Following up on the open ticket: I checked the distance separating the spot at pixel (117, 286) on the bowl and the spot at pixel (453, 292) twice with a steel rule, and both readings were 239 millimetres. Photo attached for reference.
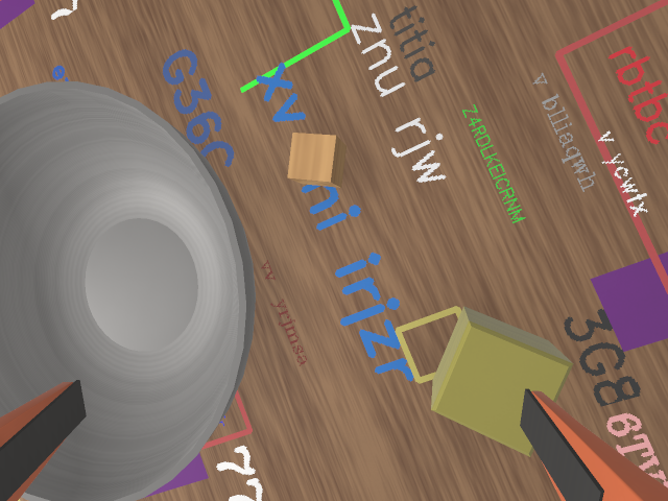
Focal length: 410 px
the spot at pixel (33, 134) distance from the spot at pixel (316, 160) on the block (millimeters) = 186
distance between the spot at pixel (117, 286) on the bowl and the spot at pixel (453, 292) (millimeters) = 239
